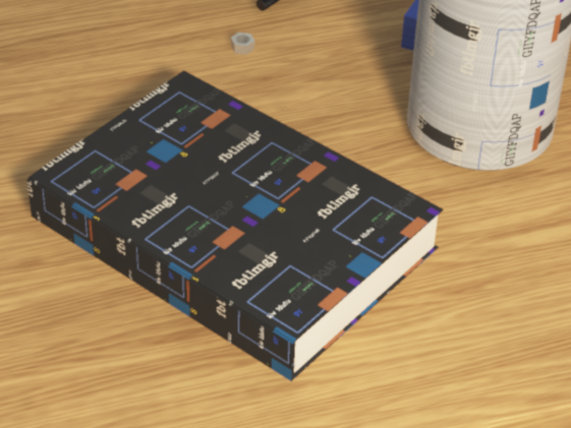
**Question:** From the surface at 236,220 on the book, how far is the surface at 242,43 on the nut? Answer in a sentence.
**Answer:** The distance from the surface at 236,220 on the book to the surface at 242,43 on the nut is 19.1cm.

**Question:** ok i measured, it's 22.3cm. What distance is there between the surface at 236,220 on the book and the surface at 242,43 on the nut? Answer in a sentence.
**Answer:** The straight-line distance between the surface at 236,220 on the book and the surface at 242,43 on the nut is 22.3cm.

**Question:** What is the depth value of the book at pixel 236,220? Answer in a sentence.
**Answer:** The book at pixel 236,220 has a depth from the camera of 92cm.

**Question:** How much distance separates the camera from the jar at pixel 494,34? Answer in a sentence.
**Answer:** The distance from the camera to the jar at pixel 494,34 is 92.7cm.

